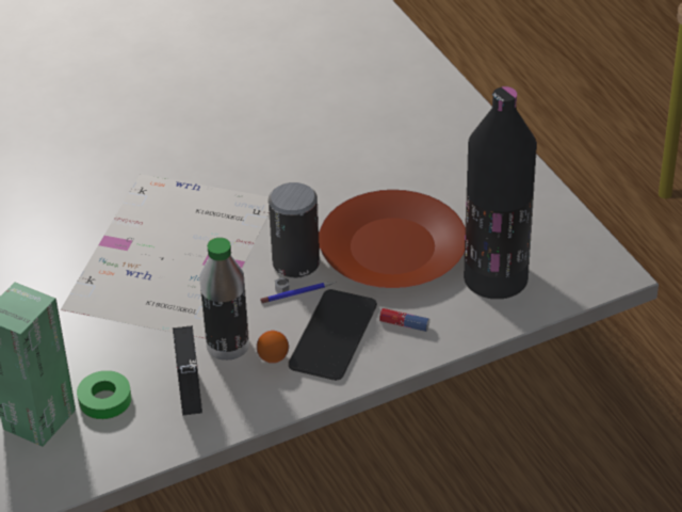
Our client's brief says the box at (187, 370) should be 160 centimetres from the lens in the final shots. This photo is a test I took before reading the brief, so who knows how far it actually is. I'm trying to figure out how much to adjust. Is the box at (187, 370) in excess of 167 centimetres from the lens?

yes

